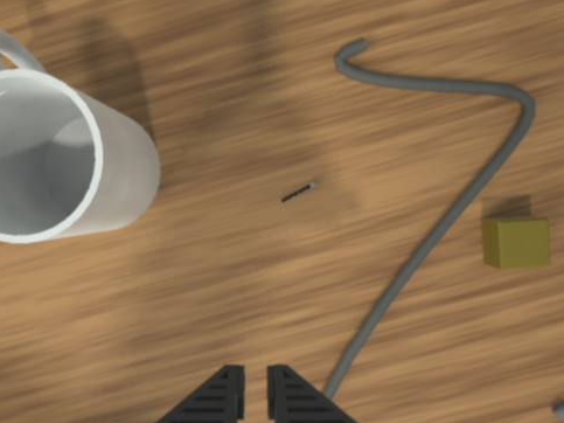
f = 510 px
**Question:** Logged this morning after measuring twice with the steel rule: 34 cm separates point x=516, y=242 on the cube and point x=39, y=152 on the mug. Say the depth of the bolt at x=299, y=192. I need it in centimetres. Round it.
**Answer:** 38

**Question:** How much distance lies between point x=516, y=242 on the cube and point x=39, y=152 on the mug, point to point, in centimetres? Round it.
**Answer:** 34

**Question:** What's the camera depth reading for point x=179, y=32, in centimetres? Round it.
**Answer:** 38

